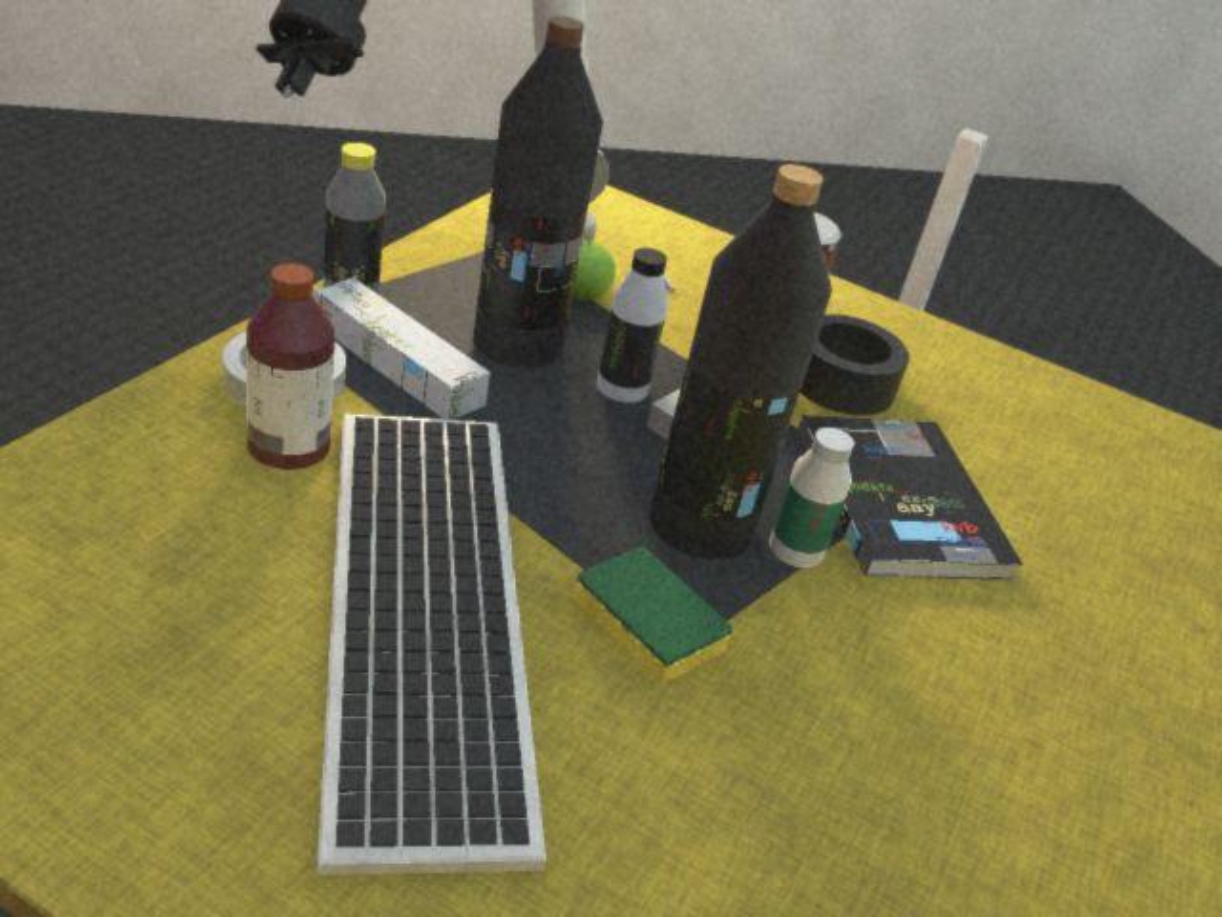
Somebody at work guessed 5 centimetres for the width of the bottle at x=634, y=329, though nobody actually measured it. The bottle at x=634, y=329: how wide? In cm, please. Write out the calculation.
Distance ~ 109.1 cm
Endpoints: (609, 318), (661, 330)
Apparent span = sqrt((661 - 609)**2 + (330 - 318)**2) = 53 px
Focal length ~ 1220 px
Actual span = distance * apparent span / focal length = 109.1 * 53 / 1220 = 4.7 cm
